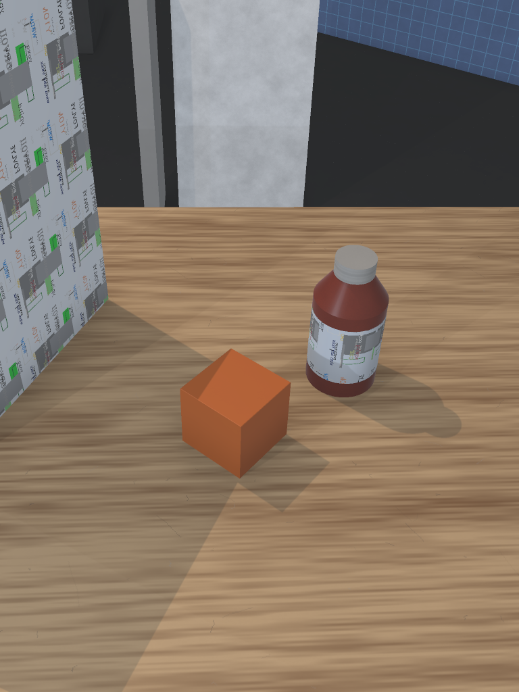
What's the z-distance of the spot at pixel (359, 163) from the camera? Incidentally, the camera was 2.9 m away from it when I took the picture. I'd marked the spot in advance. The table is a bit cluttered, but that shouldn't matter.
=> 2.9 m
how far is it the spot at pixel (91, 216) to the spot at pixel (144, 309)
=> 0.11 m
